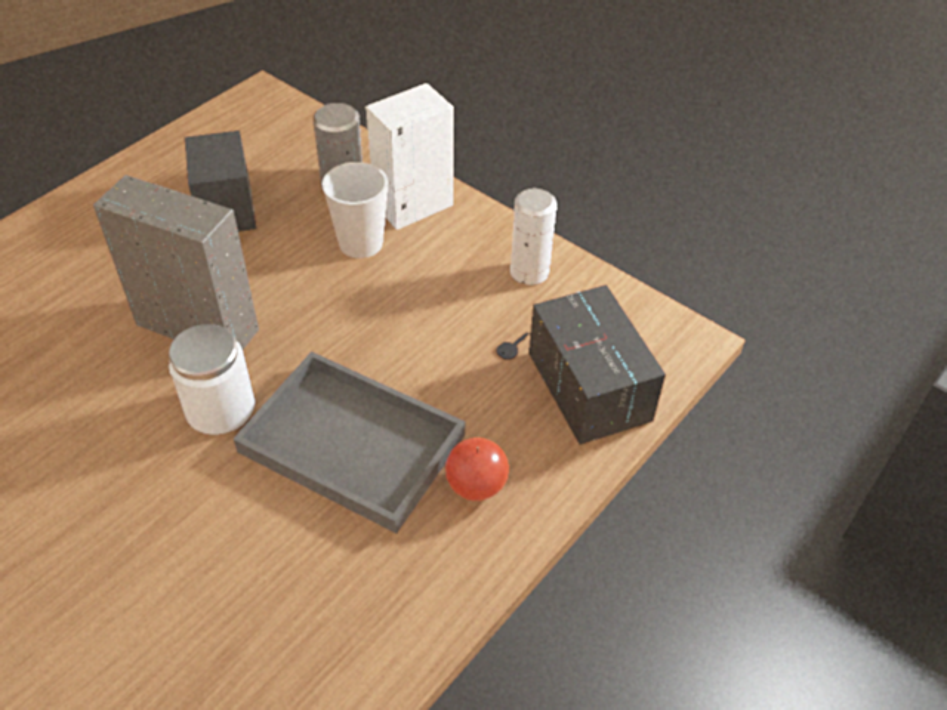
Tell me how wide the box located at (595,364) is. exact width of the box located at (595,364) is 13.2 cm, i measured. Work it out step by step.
Actual span = 13.2 cm (your figure)
No estimate is needed, so the answer is 13.2 cm.
